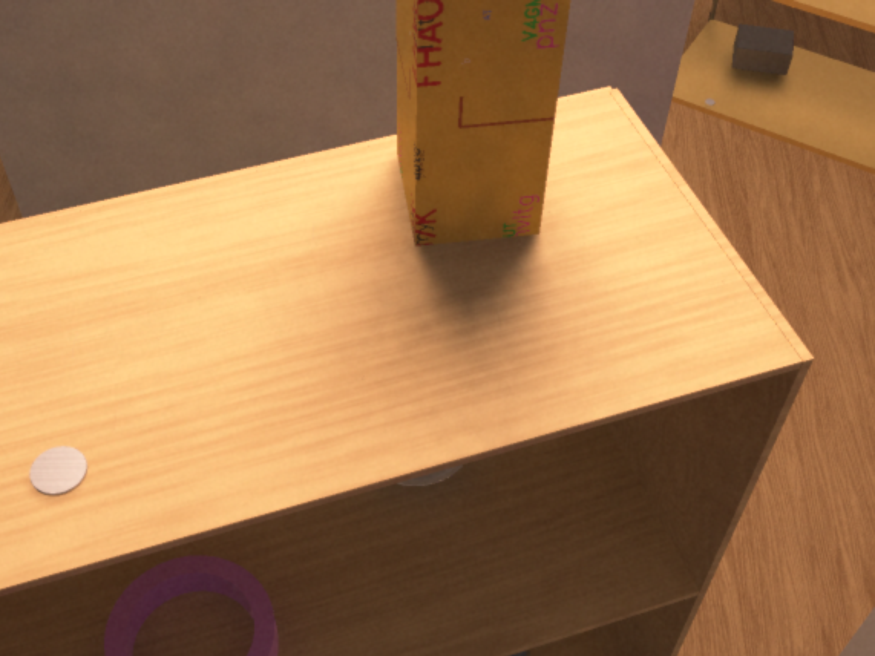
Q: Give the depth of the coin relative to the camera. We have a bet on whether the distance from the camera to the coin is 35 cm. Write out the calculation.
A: Physical size ≈ 2.4 cm
Edge pixels: (38, 490), (78, 450)
Size in the image = √((78 − 38)² + (490 − 450)²) = 57 px
Focal length ≈ 1120 px
Depth = focal length × physical size / size in the image = 1120 × 2.4 / 57 = 47.2 cm
